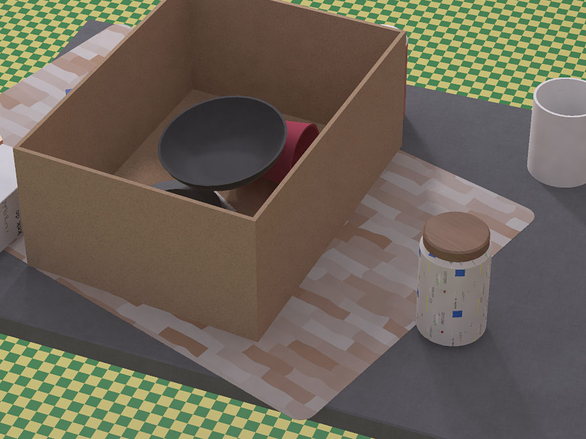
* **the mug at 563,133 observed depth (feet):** 6.8
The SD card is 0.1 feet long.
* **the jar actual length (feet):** 0.5
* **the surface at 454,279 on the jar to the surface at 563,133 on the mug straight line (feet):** 1.1
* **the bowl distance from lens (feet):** 7
